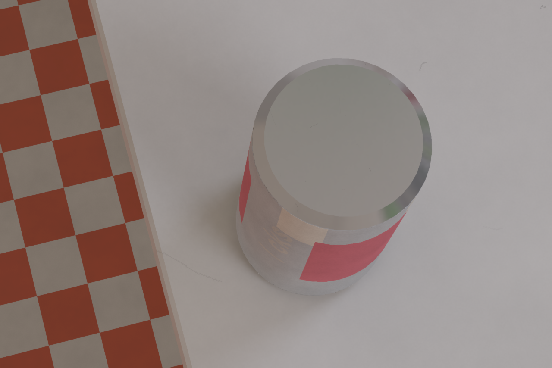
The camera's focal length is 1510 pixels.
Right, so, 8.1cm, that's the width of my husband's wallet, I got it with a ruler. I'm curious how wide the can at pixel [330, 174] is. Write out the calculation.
Depth: about 55.4 cm
Opposite edges: (252, 131), (401, 220)
Span in the image = sqrt((401 - 252)^2 + (220 - 131)^2) = 174 px
Actual span = depth * span in the image / focal length = 55.4 * 174 / 1510 = 6.4 cm
